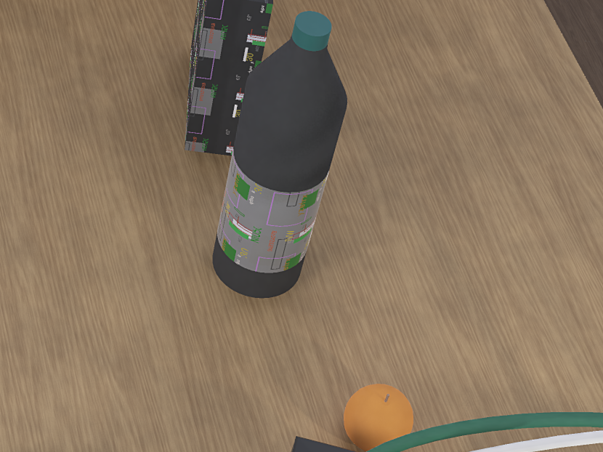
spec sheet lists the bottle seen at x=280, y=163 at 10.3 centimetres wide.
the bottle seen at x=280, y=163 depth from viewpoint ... 136.7 centimetres
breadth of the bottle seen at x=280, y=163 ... 10.3 centimetres
